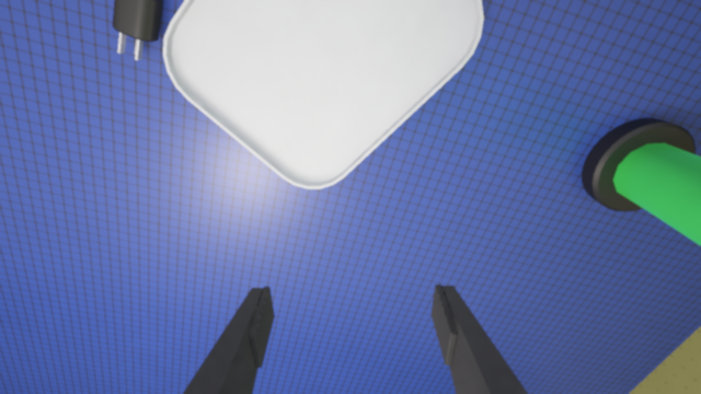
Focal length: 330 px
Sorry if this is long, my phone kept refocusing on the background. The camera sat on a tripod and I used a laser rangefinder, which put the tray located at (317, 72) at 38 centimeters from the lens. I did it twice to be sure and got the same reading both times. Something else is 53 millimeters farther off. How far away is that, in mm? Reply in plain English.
It works out to 433 millimeters.
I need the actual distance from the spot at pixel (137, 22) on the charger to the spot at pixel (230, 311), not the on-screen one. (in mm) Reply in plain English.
The 3D distance between the spot at pixel (137, 22) on the charger and the spot at pixel (230, 311) comes to 429 millimeters.
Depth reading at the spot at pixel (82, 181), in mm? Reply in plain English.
The spot at pixel (82, 181) sits 442 millimeters from the camera.
